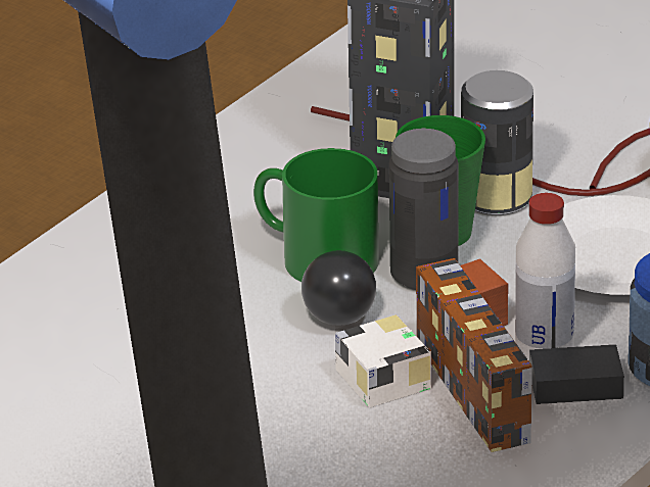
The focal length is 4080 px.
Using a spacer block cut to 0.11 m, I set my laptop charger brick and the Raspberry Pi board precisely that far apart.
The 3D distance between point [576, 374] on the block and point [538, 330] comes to 0.06 m.
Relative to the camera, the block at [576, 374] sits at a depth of 3.51 m.
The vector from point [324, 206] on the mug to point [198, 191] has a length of 0.76 m.
